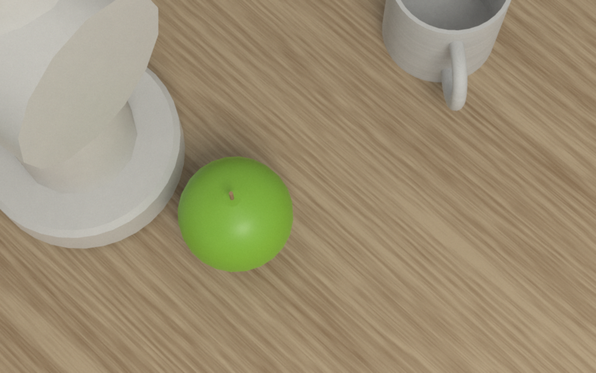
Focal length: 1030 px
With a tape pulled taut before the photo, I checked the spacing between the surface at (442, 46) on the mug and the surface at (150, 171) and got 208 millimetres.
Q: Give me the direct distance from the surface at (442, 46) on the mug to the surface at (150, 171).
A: 208 millimetres.
